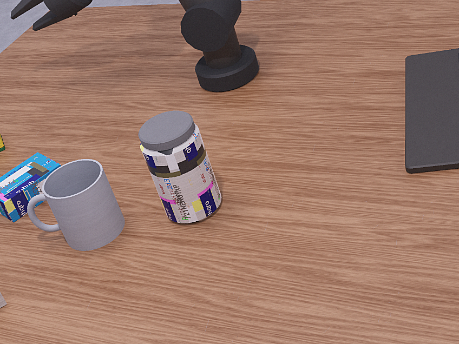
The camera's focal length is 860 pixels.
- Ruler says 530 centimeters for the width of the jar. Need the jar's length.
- approximately 15.7 centimeters
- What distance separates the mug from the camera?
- approximately 118.1 centimeters
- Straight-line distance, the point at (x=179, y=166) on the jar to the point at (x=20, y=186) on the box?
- approximately 31.8 centimeters
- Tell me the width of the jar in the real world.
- That 530 centimeters doesn't fit this picture. I'd estimate 8.1 centimeters.
